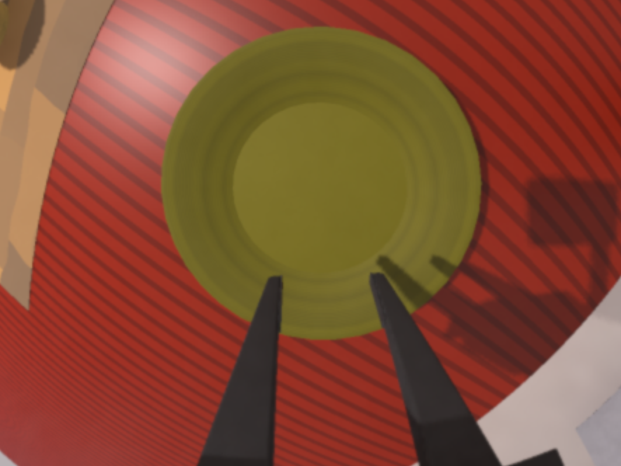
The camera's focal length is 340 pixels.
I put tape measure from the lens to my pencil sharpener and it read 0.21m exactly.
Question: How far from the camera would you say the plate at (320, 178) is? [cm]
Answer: 19.2 cm

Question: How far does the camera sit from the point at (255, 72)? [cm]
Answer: 16.4 cm

